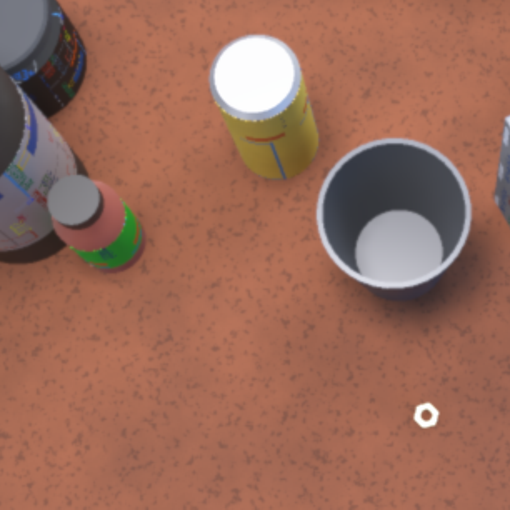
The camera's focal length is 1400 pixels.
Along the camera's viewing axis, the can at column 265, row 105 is 79.9 cm out.
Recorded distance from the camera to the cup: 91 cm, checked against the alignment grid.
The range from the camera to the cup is 91 cm.
